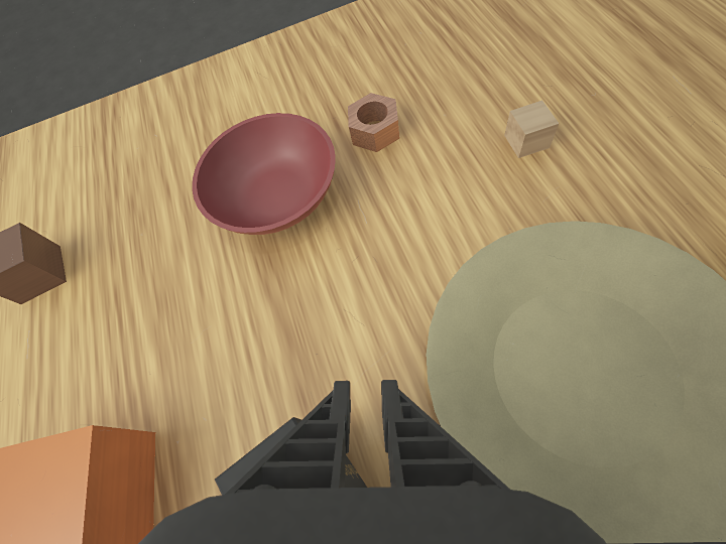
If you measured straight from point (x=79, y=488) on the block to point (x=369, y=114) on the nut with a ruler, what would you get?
It's about 255 millimeters.
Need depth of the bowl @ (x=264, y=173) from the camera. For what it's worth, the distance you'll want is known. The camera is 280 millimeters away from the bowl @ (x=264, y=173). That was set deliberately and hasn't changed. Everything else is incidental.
It's 280 millimeters, as stated.
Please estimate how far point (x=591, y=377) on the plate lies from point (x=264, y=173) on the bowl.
231 millimeters
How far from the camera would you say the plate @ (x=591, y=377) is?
195 millimeters from the camera.
